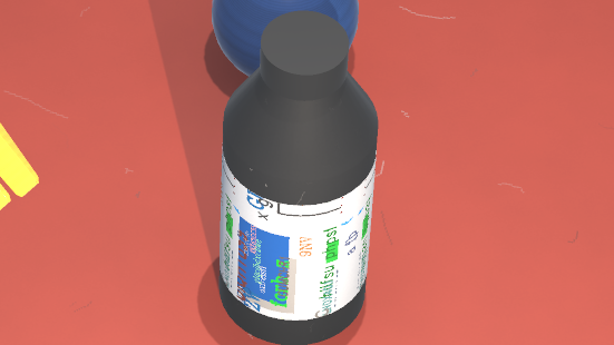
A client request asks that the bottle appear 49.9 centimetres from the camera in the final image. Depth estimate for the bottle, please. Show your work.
Actual size ≈ 5.3 cm
Opposite edges: (222, 173), (373, 183)
Size in pixels = √((373 - 222)² + (183 - 173)²) = 151 px
Focal length ≈ 3350 px
Distance from the camera = focal length × actual size / size in pixels = 3350 × 5.3 / 151 = 117.6 cm
